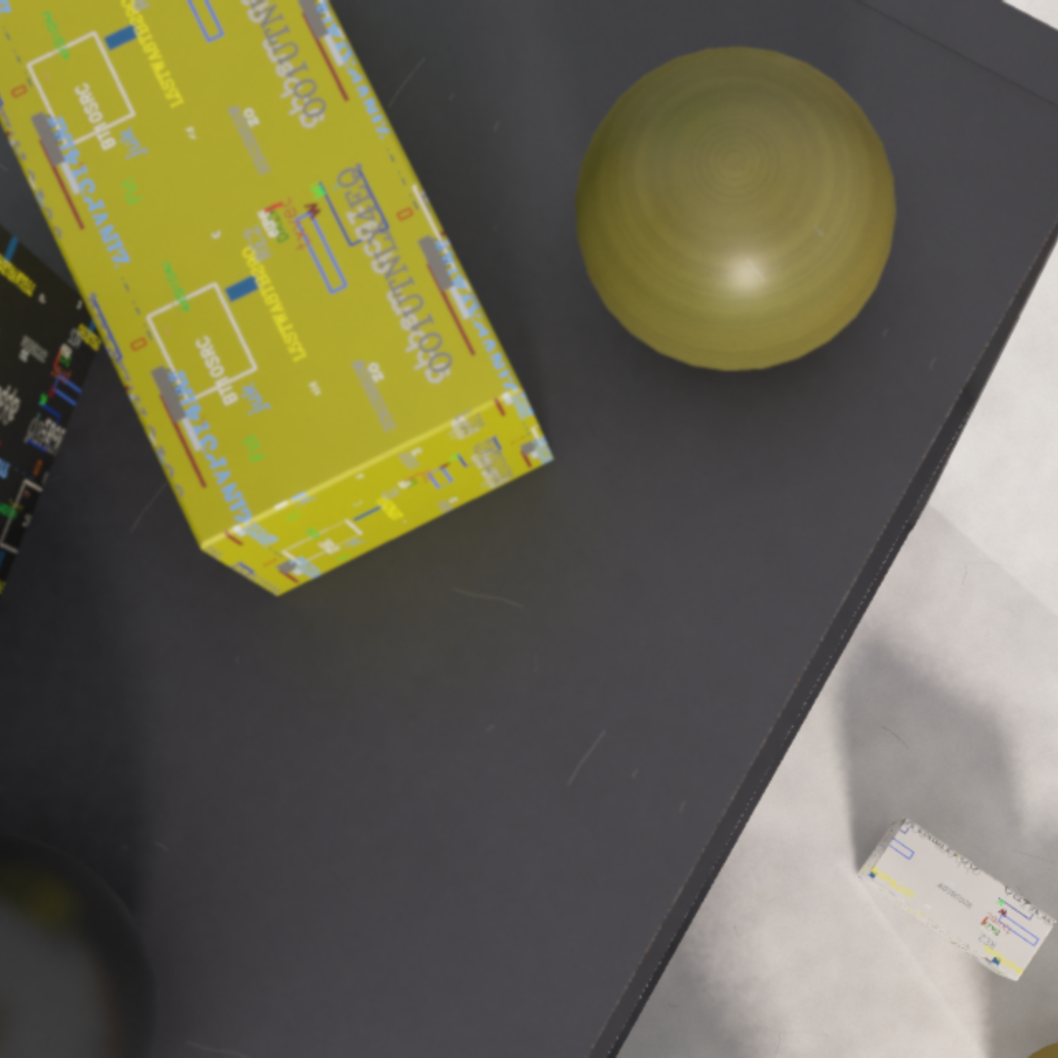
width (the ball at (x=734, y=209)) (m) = 0.064
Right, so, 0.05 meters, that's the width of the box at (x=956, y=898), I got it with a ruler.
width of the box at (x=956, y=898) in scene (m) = 0.05
